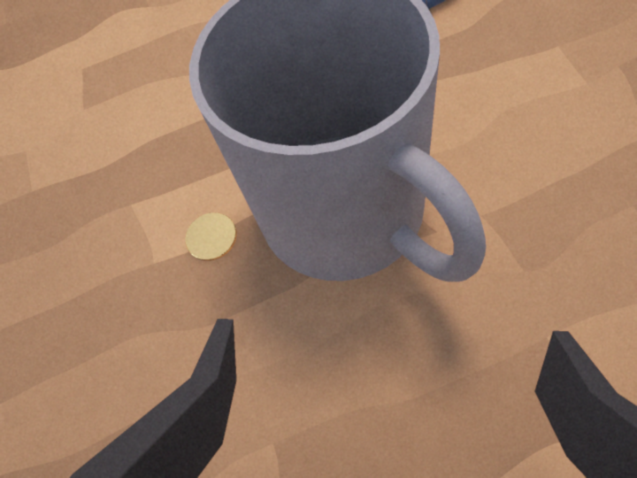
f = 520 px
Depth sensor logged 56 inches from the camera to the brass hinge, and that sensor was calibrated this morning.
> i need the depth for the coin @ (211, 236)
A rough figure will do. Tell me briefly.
The coin @ (211, 236) sits 10 inches from the camera.
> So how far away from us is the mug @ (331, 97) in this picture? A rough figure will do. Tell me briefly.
In camera coordinates, the mug @ (331, 97) has a depth of 9 inches.
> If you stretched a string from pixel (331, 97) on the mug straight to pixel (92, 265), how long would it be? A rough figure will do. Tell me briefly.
Pixel (331, 97) on the mug and pixel (92, 265) are 5 inches apart.
